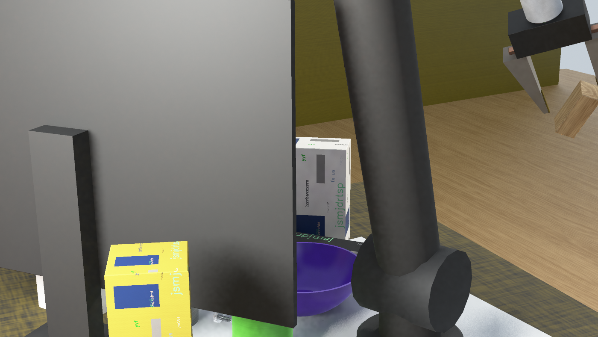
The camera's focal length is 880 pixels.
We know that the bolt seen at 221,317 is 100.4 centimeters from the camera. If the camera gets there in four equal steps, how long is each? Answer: 25.1 centimeters
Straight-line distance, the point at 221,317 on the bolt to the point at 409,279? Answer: 25.4 centimeters
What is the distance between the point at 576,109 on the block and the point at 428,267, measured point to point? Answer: 40.8 centimeters
